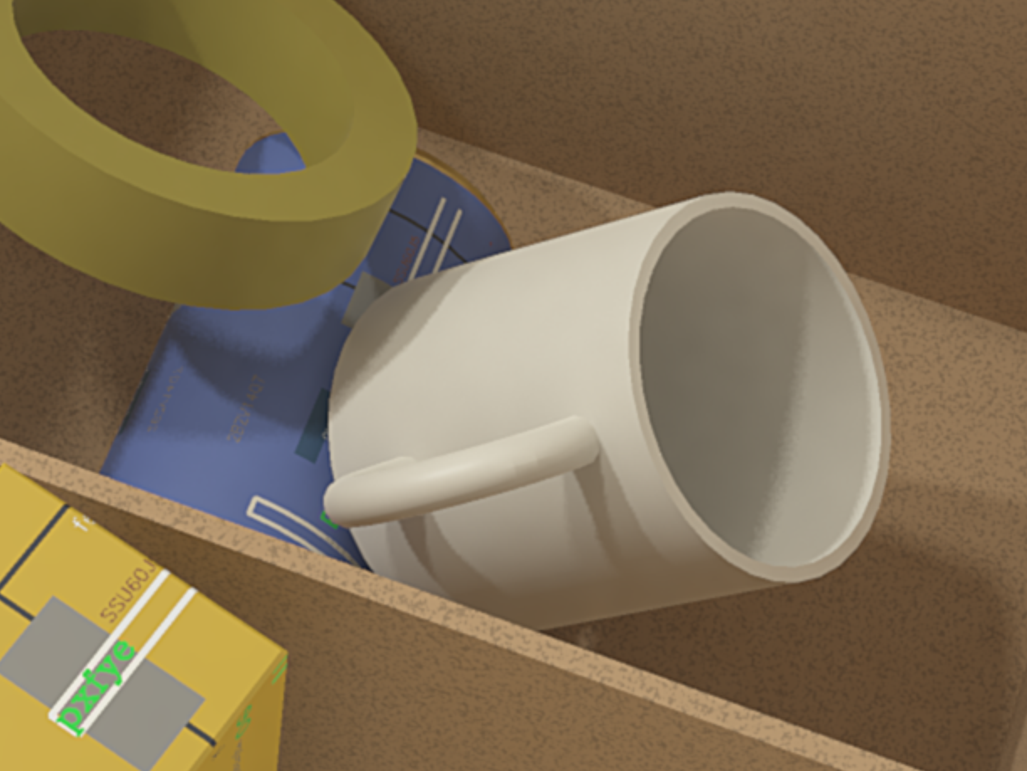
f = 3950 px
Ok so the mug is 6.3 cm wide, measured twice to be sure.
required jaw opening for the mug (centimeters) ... 6.3
